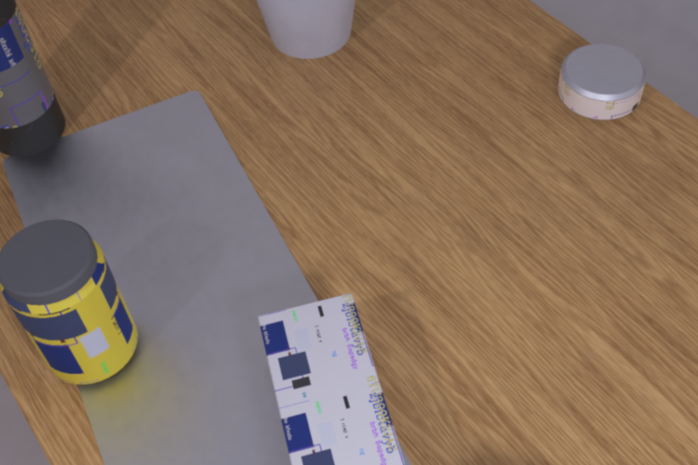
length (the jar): 14.1 cm
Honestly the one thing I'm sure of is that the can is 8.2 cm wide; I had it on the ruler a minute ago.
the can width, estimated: 8.2 cm
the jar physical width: 7.5 cm
